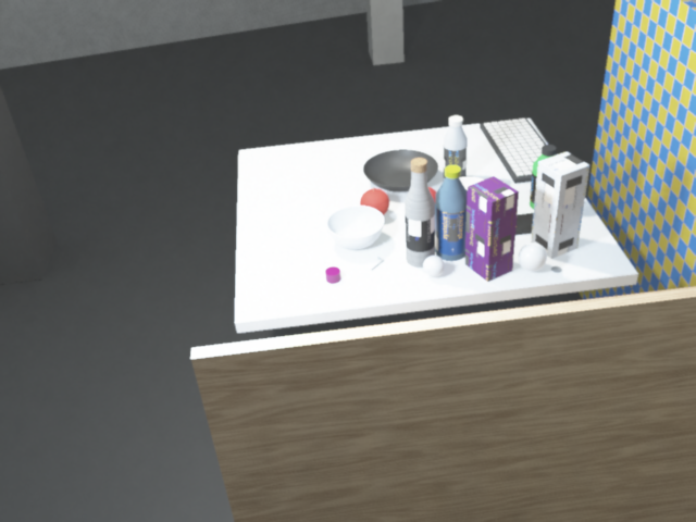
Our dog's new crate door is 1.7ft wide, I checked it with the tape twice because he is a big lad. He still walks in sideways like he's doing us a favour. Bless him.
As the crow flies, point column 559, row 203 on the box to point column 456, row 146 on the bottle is 1.1ft.
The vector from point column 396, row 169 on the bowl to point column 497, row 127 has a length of 1.1ft.
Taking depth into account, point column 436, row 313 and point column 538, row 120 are 4.7ft apart.
